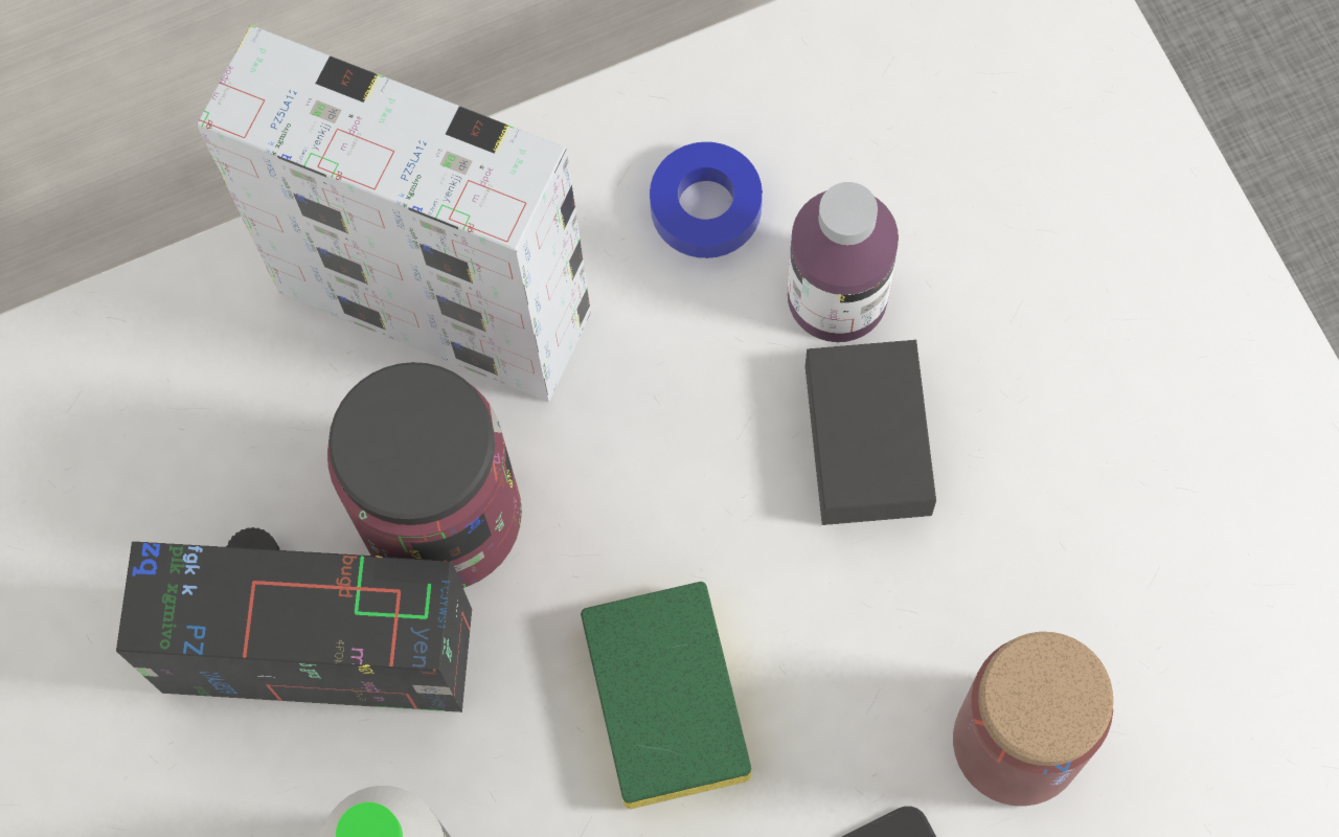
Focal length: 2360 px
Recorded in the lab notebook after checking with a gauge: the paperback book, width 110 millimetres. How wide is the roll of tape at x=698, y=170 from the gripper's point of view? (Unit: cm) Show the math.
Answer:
Depth ≈ 133.3 cm
Opposite edges: (650, 199), (762, 199)
Span in the image = 762 − 650 = 112 px
Physical span = depth × span in the image / focal length = 133.3 × 112 / 2360 = 6.3 cm
